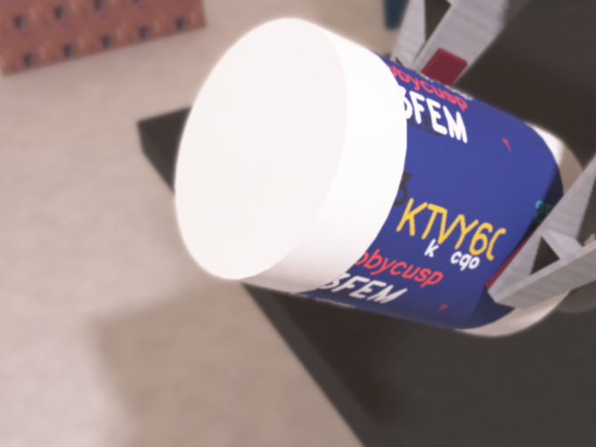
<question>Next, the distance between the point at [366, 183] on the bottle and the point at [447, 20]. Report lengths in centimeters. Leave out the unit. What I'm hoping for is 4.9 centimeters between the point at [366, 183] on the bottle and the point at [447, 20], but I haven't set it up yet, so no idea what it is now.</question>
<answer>6.7</answer>
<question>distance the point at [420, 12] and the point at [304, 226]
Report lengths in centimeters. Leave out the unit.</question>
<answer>8.6</answer>
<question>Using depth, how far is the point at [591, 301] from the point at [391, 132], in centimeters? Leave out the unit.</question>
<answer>9.7</answer>
